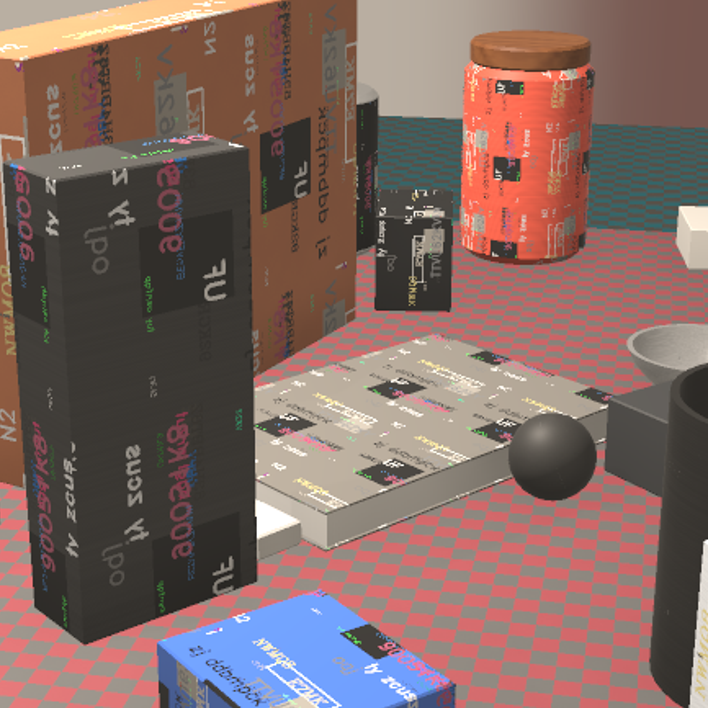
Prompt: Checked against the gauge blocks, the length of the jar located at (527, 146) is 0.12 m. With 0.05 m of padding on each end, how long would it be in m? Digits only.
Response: 0.22

